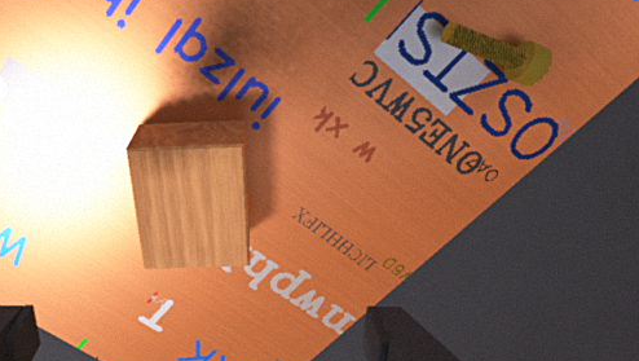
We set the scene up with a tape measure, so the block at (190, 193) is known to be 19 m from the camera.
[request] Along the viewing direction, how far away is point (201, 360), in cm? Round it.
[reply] It's roughly 26 cm from the lens.
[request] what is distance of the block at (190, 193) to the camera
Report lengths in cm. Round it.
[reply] About 19 cm, going by the photo. Is 19 m a typo?
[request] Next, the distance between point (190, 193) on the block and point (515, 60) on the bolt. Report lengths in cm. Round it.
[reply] Roughly 13 cm in a straight line.
